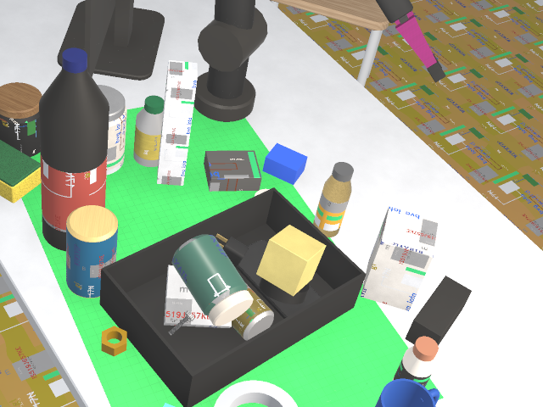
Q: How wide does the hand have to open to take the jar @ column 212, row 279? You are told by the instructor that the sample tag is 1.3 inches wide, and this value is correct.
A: 2.5 inches
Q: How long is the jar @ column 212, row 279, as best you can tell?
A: 4.7 inches
